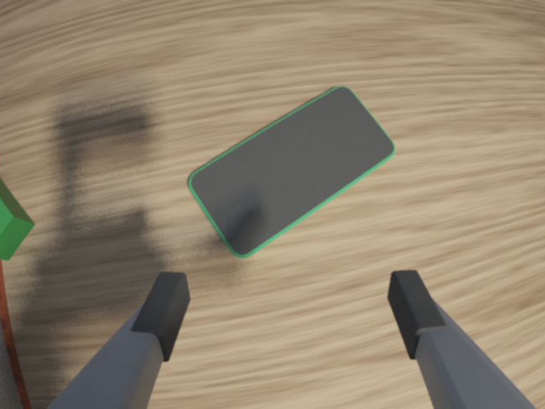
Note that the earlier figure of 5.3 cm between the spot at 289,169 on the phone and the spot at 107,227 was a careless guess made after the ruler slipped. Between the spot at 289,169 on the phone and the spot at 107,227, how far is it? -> Approximately 14.4 cm.
